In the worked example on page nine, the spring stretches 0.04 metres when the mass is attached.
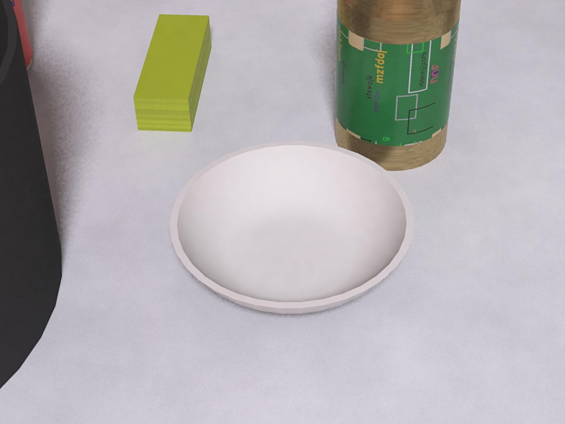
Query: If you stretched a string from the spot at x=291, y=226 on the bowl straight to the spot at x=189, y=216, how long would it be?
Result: 0.05 metres
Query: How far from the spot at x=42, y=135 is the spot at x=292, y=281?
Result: 0.16 metres
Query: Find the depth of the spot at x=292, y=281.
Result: 0.43 metres
